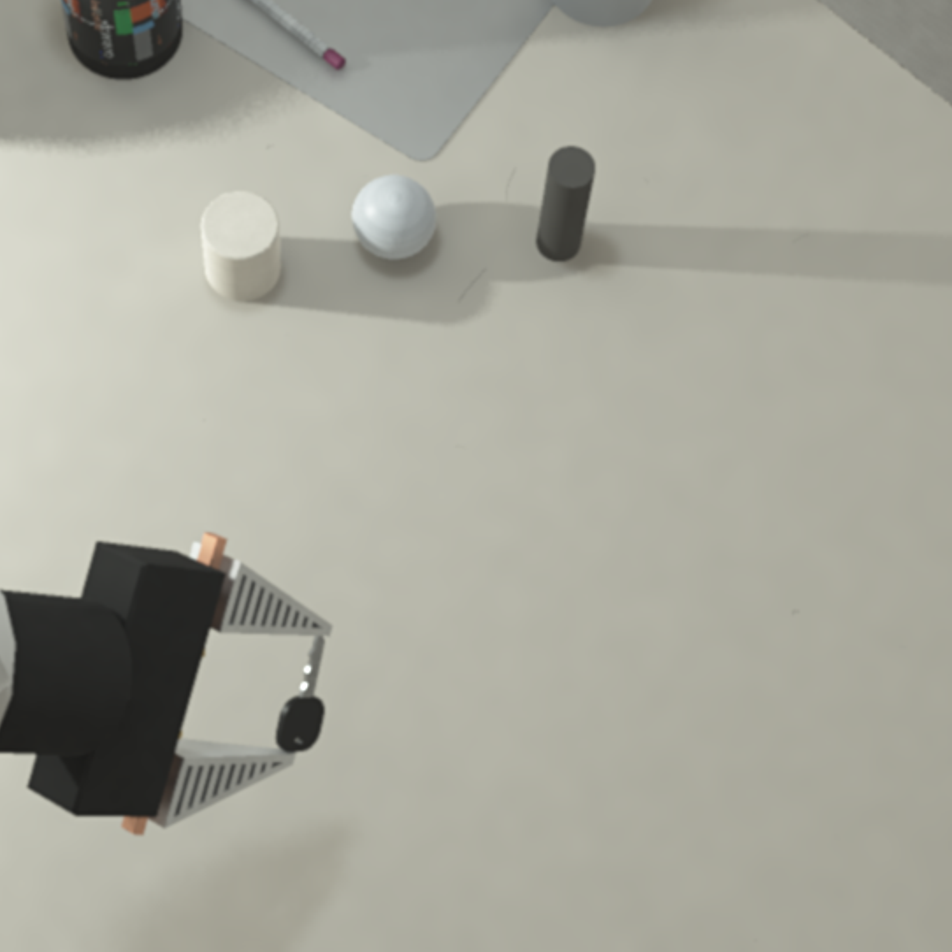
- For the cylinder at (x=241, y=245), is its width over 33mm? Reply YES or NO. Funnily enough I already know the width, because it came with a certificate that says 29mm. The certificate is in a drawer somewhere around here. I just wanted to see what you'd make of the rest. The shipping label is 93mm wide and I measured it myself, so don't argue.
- NO
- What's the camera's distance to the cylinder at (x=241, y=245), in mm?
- That's 980mm.
